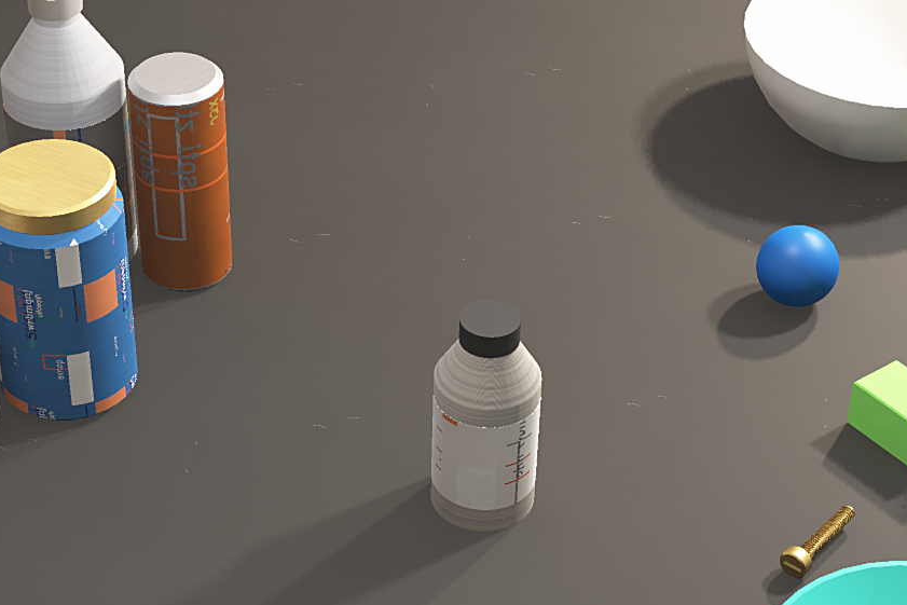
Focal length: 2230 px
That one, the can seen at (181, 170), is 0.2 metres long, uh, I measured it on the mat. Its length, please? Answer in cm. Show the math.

Real span = 20.0 cm (given)
No estimate is needed, so the answer is 20.0 cm.
